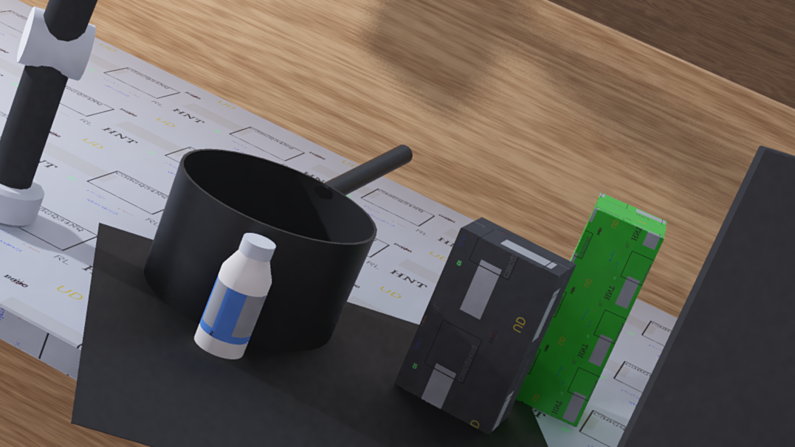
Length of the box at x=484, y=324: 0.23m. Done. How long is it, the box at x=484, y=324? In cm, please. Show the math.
True size = 23.0 cm (given)
There's nothing to calculate: the length is 23.0 cm.
